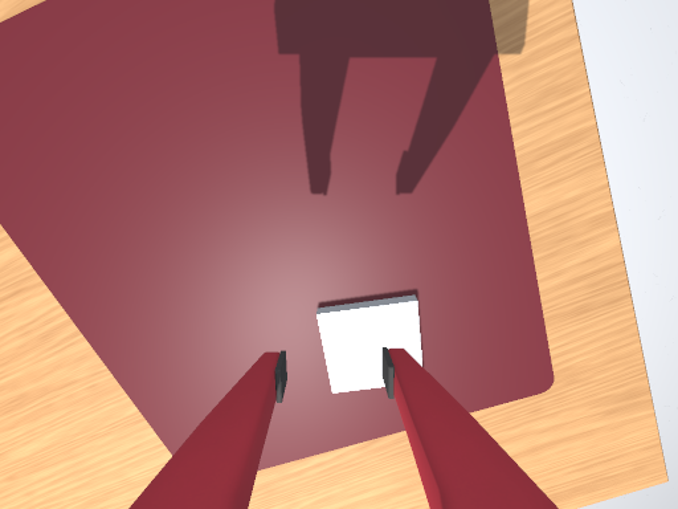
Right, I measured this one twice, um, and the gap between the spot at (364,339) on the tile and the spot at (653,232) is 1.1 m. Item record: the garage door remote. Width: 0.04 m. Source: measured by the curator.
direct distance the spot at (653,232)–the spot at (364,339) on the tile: 1.1 m
